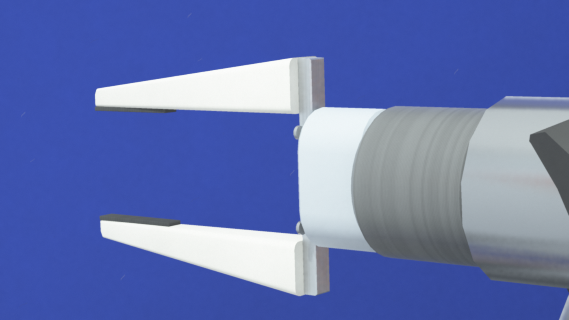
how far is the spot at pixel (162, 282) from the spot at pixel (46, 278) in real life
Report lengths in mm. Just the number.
125
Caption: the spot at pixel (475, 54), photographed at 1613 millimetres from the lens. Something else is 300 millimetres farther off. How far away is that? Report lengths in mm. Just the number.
1913
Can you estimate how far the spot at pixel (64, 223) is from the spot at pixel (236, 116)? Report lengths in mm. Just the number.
222
